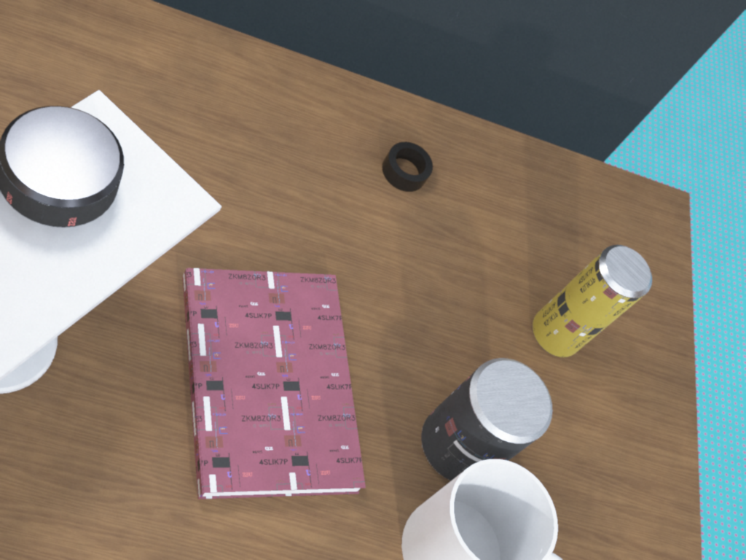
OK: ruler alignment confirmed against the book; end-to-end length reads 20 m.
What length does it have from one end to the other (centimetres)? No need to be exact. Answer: 20 m can't be right. It looks like about 20 cm.
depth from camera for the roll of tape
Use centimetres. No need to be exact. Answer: 110 cm
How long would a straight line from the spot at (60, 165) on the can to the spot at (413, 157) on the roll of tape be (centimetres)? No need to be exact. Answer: 43 cm
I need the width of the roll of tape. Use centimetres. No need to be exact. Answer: 5 cm
